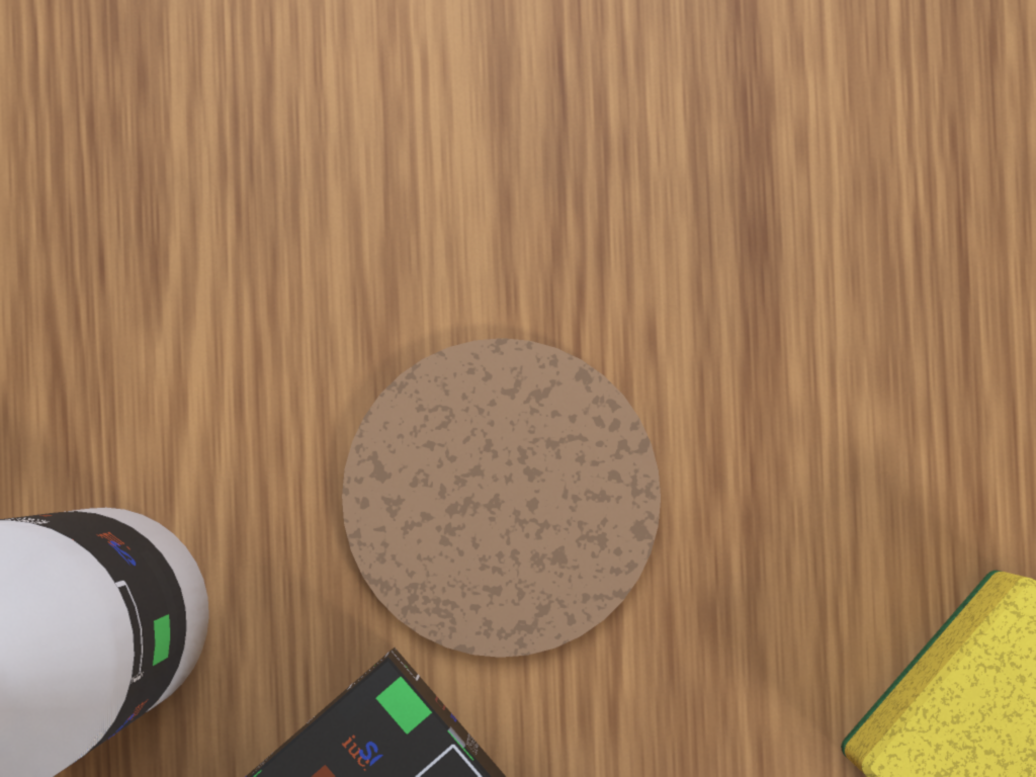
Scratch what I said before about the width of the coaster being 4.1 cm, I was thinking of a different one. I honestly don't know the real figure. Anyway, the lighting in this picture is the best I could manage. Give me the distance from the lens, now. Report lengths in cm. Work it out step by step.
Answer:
Real size ≈ 8.9 cm
Endpoints: (389, 609), (613, 385)
Size in pixels = √((613 − 389)² + (609 − 385)²) = 317 px
Focal length ≈ 2080 px
Distance from the camera = focal length × real size ÷ size in pixels = 2080 × 8.9 ÷ 317 = 58.4 cm
